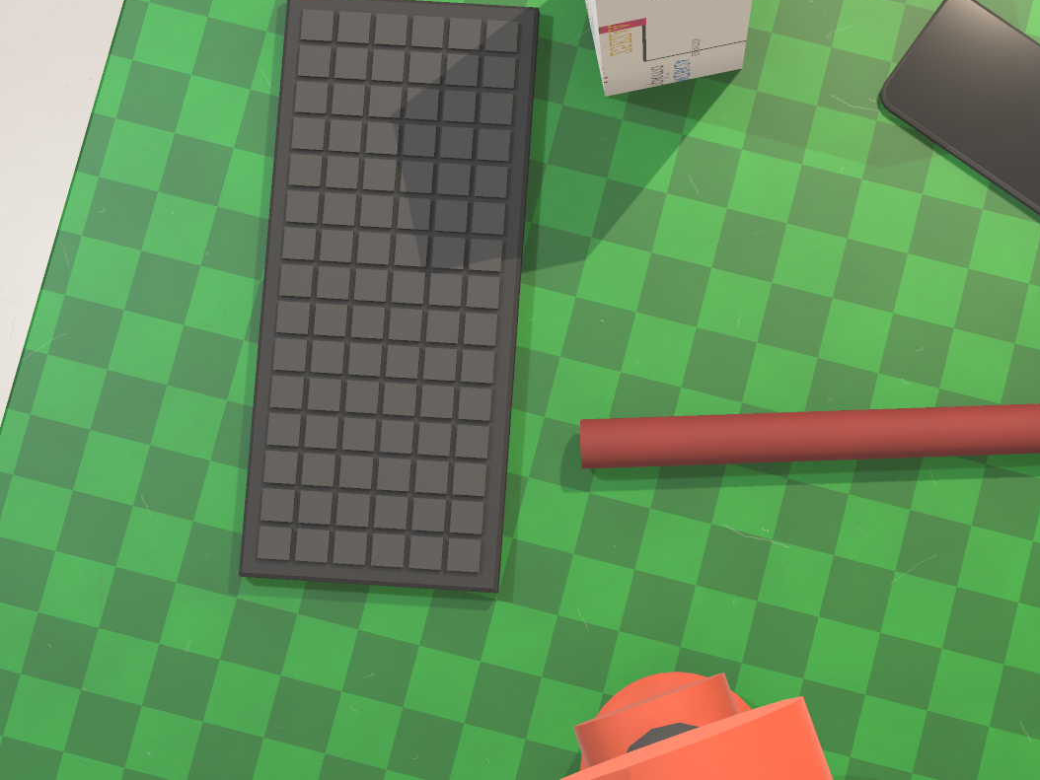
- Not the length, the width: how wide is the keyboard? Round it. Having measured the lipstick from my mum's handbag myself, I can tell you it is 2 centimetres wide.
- 13 centimetres
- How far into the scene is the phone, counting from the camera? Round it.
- 117 centimetres
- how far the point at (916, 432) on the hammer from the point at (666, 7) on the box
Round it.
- 25 centimetres
